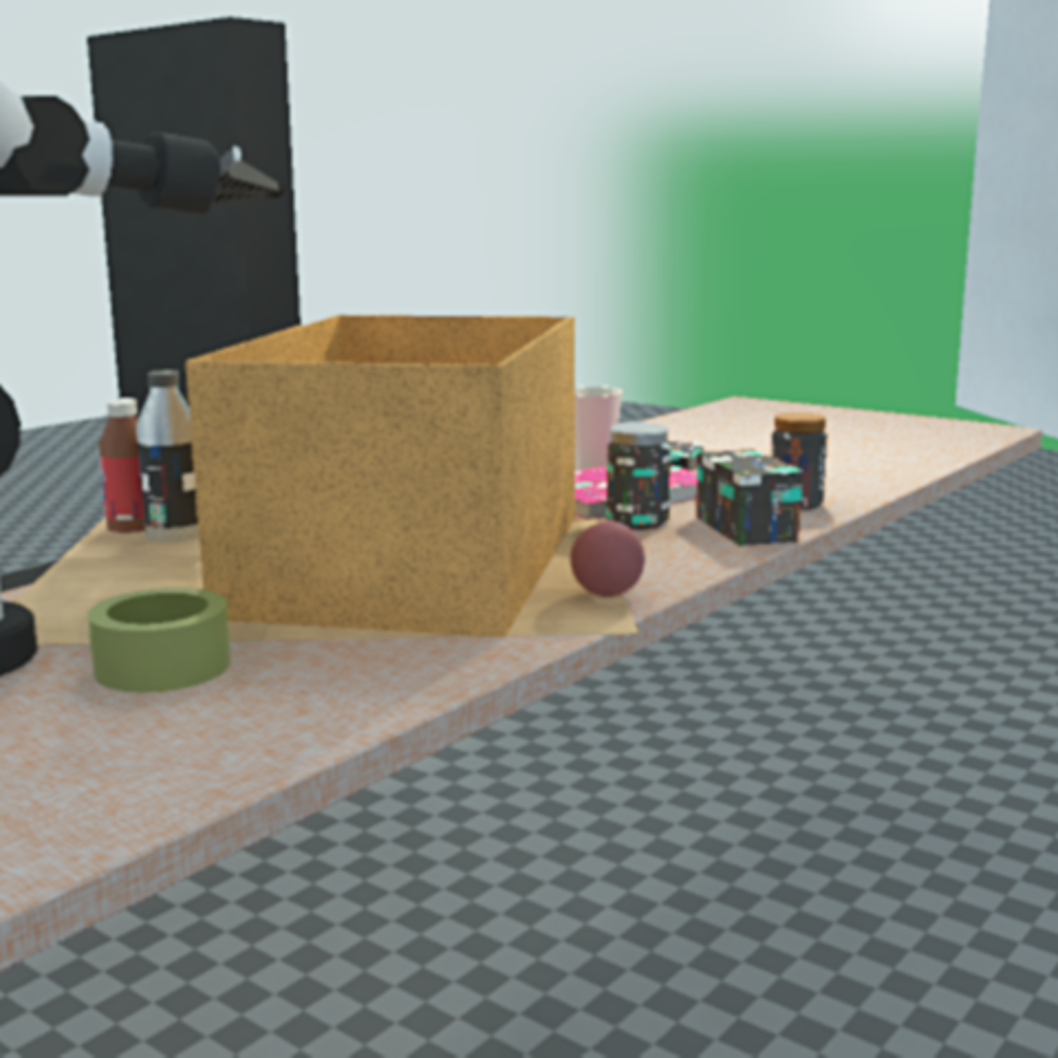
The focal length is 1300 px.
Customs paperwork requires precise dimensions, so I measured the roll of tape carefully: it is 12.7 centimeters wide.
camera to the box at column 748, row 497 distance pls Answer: 166.9 centimeters.
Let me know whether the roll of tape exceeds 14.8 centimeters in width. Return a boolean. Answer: false
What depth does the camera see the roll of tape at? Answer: Depth: 121.7 centimeters.
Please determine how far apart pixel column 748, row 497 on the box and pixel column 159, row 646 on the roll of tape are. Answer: 79.8 centimeters
